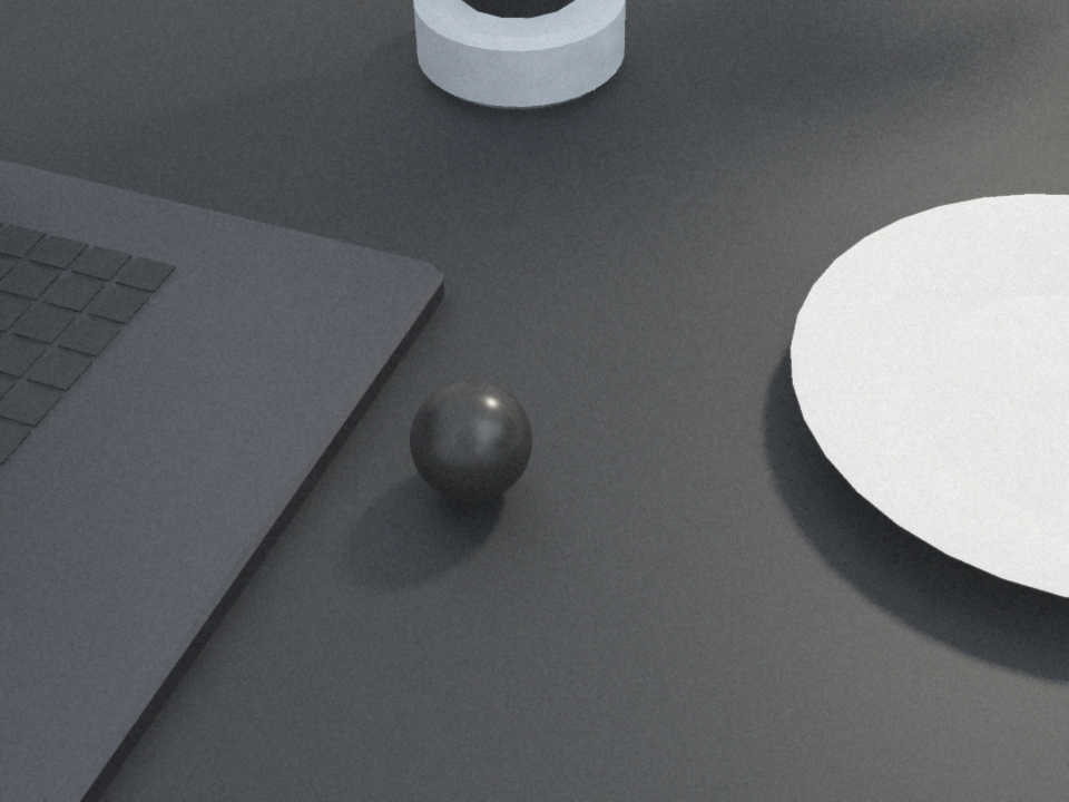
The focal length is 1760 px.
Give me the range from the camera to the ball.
21.6 inches.
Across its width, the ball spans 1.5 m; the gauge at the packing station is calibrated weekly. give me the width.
1.5 m can't be right. It looks like about 1.5 inches.
